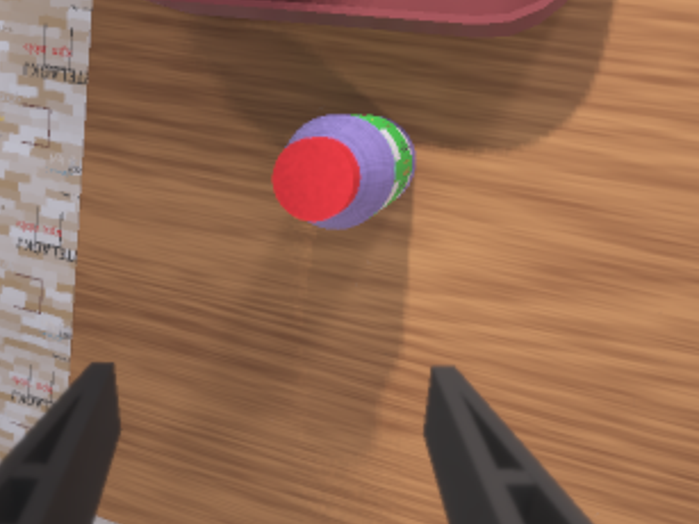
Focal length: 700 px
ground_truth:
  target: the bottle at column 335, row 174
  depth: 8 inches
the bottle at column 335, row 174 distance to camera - 8 inches
